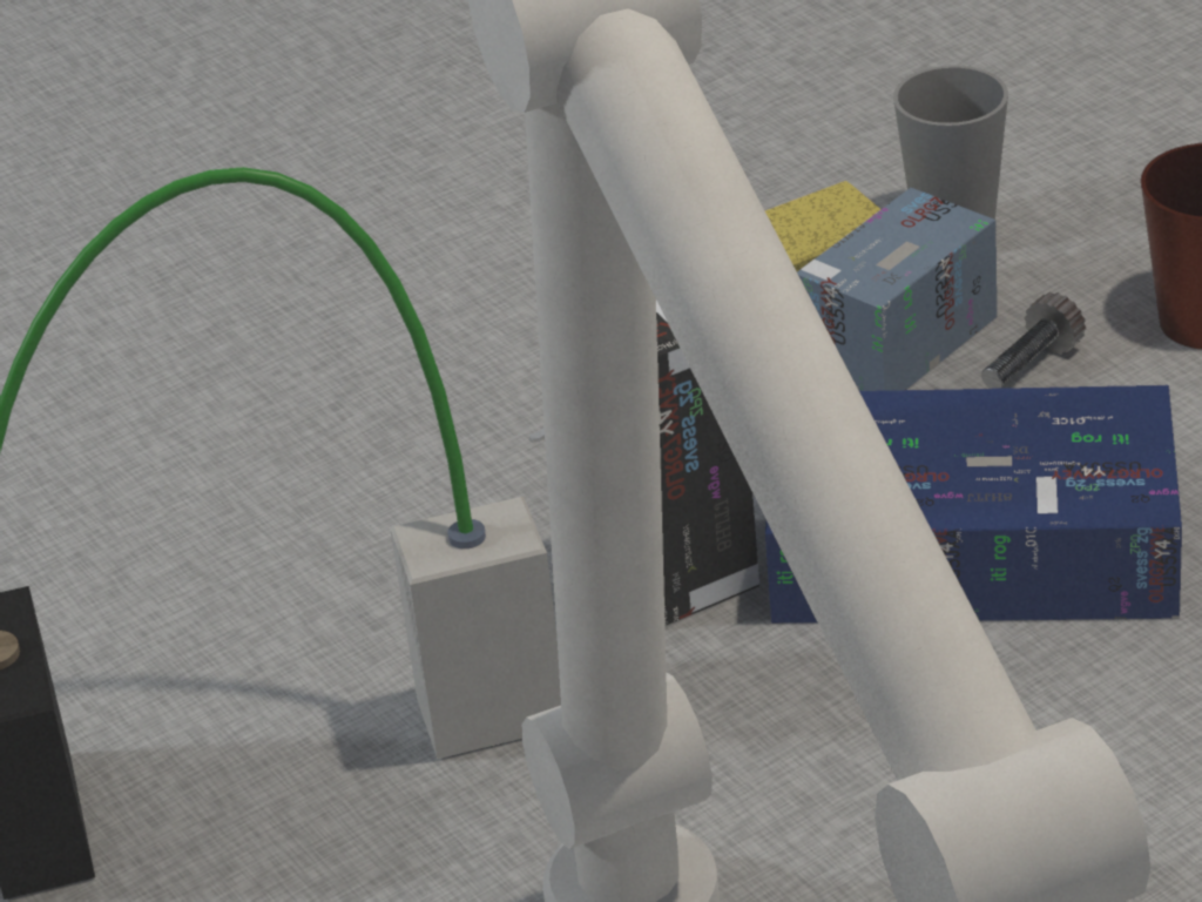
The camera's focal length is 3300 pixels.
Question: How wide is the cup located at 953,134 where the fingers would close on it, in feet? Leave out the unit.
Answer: 0.2

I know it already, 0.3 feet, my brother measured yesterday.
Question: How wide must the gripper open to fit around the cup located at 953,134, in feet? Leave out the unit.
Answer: 0.3

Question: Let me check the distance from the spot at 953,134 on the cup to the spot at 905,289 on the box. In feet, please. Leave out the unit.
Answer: 0.6

